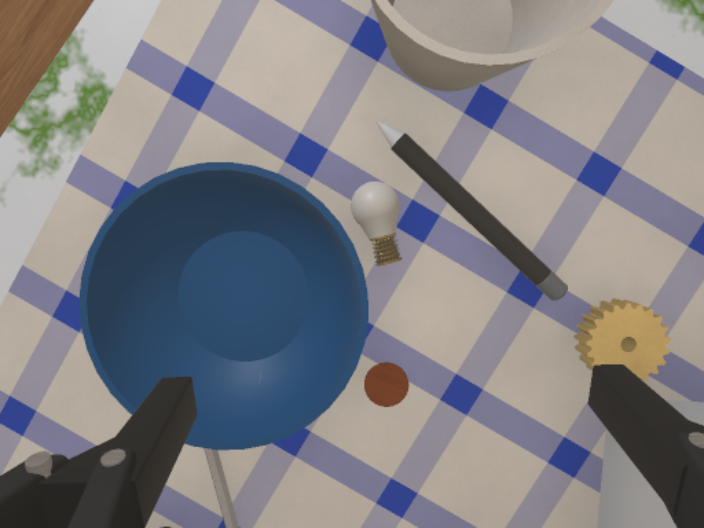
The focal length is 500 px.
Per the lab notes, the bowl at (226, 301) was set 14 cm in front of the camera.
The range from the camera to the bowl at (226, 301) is 14 cm.
